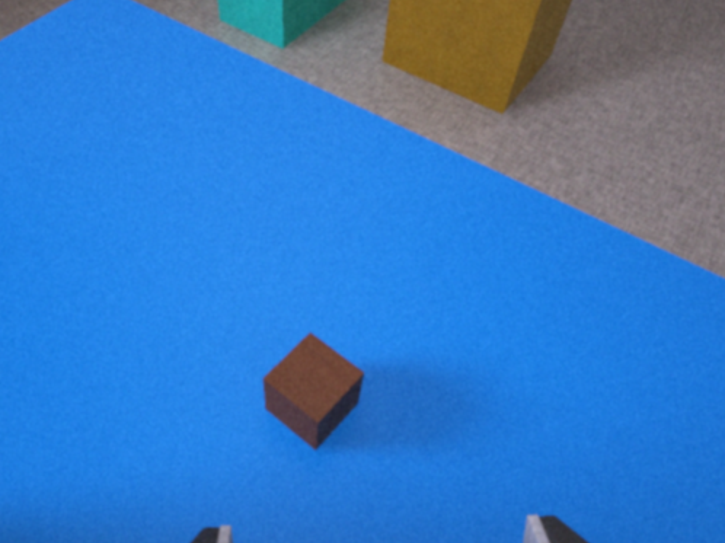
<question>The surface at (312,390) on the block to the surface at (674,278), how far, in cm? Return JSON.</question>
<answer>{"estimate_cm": 14.1}</answer>
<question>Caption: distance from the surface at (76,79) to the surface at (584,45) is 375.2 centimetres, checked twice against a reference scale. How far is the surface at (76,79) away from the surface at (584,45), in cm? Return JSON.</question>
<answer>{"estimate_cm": 375.2}</answer>
